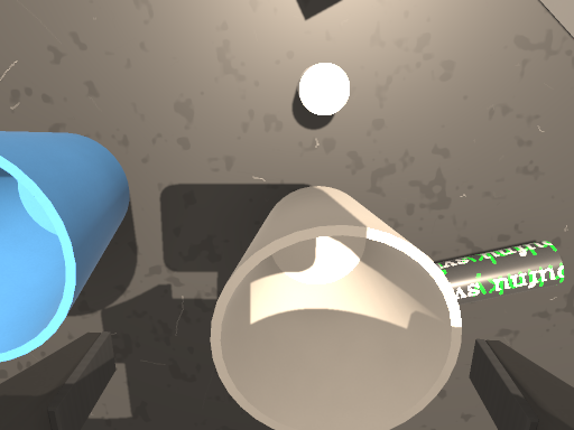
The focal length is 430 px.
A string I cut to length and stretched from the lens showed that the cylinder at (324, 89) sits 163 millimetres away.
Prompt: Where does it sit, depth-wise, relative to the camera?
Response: Depth: 163 millimetres.

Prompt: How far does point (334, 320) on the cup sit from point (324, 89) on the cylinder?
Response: Straight line: 96 millimetres.

